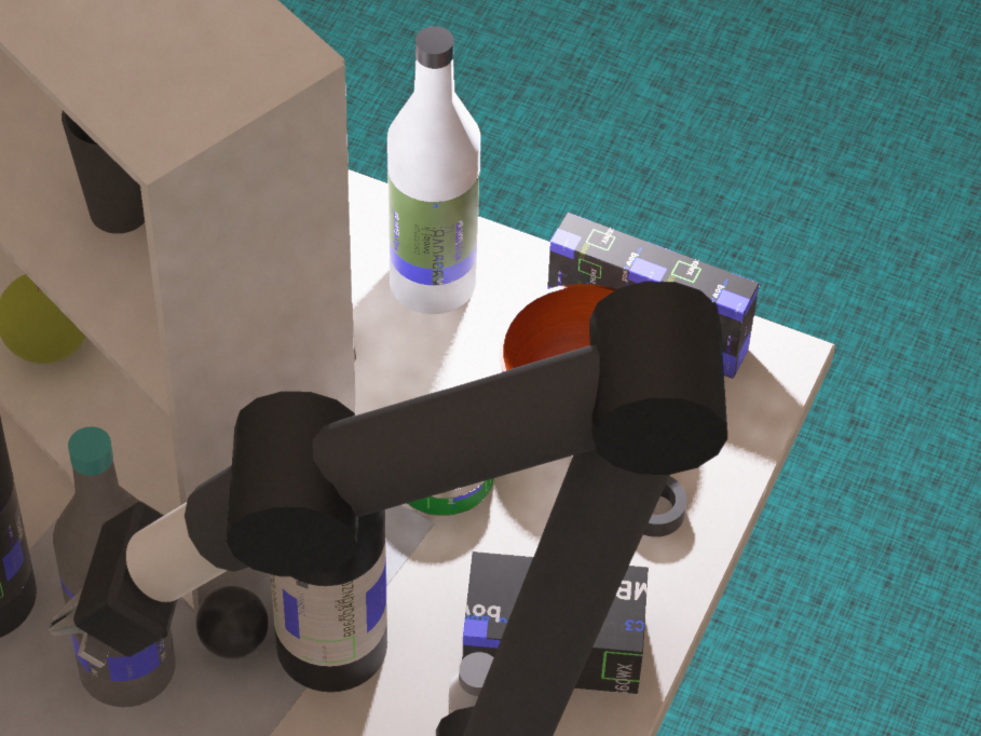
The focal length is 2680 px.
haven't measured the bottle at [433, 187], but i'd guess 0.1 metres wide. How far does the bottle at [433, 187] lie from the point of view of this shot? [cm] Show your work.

True size ≈ 7.4 cm
Endpoints: (387, 169), (478, 169)
Size in pixels = 478 - 387 = 91 px
Depth = focal length * true size / size in pixels = 2680 * 7.4 / 91 = 217.9 cm
